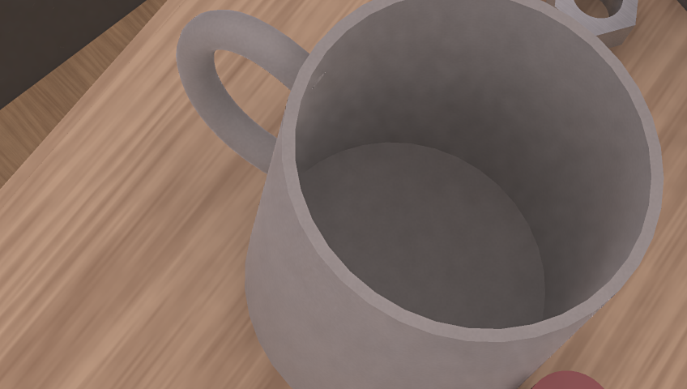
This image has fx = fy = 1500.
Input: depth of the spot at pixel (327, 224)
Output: 43.1 cm
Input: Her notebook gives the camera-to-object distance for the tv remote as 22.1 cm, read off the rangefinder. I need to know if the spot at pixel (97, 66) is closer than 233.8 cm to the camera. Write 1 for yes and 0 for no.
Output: 1
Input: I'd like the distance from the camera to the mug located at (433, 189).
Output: 44 cm
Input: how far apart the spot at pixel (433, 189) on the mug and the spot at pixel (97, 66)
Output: 131.6 cm
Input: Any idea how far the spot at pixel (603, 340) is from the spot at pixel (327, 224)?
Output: 8.7 cm
